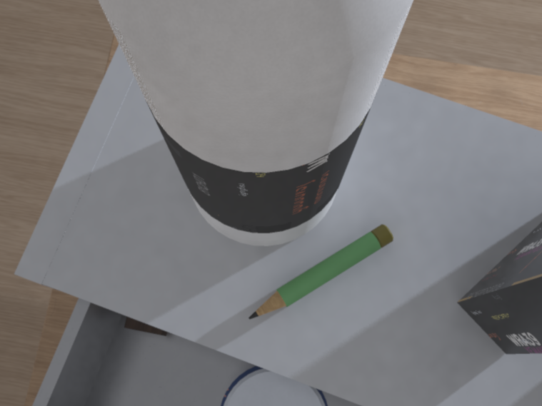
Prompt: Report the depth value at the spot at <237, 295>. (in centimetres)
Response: Approx. 37.9 cm.

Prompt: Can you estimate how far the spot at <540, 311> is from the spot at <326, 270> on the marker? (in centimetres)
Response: Approx. 11.9 cm.

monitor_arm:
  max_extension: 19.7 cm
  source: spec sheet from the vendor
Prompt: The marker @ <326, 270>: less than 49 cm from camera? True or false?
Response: True.

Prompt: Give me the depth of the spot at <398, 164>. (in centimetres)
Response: Approx. 39.6 cm.

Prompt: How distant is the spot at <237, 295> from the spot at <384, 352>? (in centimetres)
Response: Approx. 8.7 cm.

